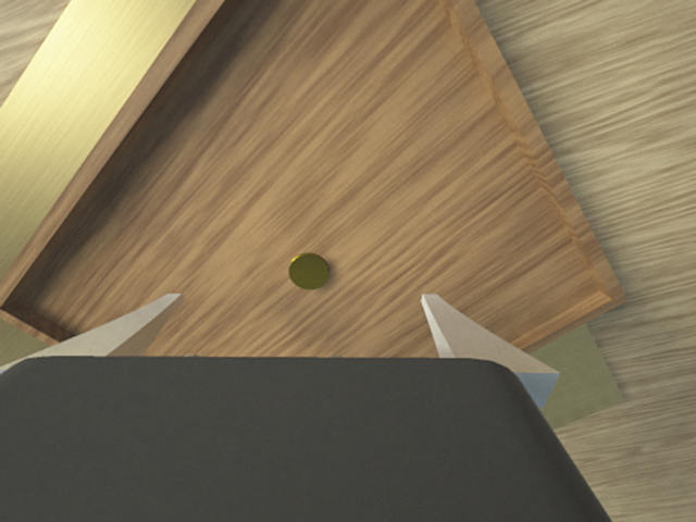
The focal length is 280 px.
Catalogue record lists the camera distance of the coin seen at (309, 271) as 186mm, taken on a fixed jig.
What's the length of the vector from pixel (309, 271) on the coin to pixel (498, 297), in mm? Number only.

137

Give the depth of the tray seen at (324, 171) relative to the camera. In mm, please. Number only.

161

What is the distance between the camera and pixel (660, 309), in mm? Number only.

218

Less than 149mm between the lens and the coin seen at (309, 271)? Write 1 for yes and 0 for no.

0

